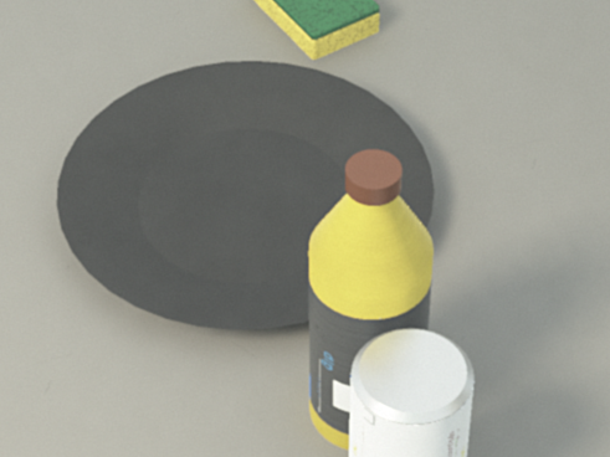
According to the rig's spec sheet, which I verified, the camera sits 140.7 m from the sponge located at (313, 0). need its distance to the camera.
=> 140.7 m can't be right. It looks like about 140.7 centimeters.
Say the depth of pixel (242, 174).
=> 131.5 centimeters.
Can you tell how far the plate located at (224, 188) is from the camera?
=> 130.7 centimeters.
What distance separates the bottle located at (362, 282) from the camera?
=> 105.5 centimeters.
